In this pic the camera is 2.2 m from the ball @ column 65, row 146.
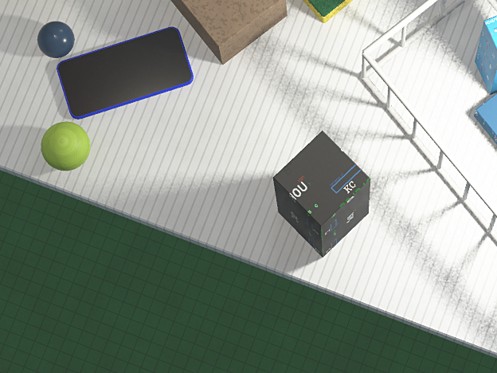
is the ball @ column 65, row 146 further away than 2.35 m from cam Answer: no
